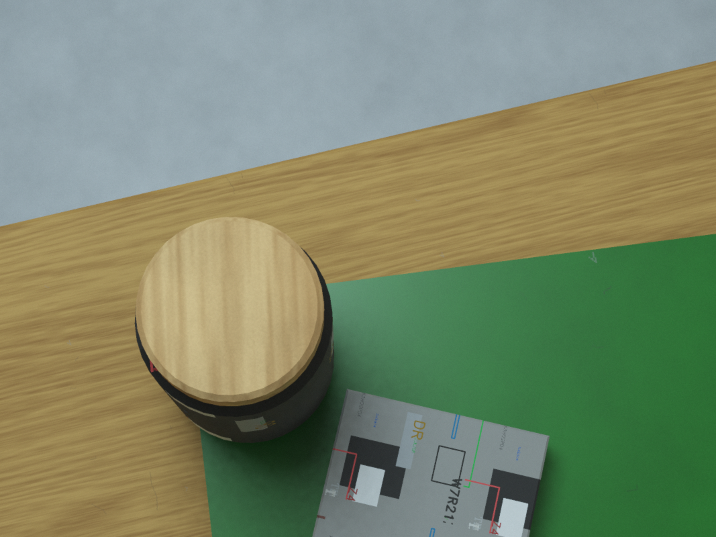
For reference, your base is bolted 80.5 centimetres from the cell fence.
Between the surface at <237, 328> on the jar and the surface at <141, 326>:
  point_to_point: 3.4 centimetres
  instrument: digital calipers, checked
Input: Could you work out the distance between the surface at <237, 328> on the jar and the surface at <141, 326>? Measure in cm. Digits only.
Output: 3.4
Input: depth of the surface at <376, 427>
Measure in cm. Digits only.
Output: 65.6
